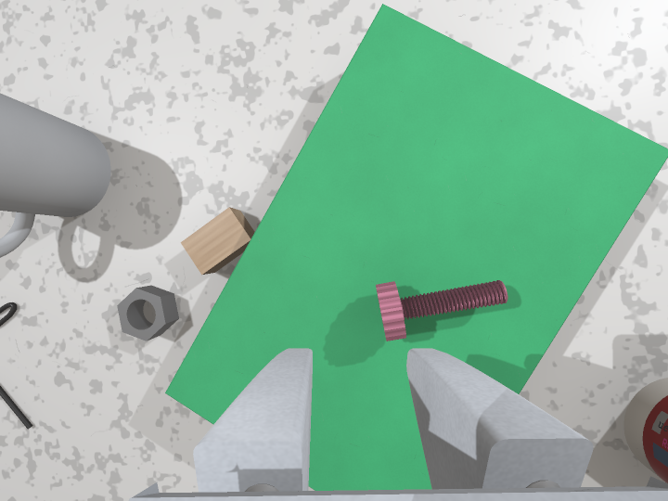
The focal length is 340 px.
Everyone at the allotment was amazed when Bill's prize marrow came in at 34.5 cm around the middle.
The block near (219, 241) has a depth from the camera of 22.2 cm.
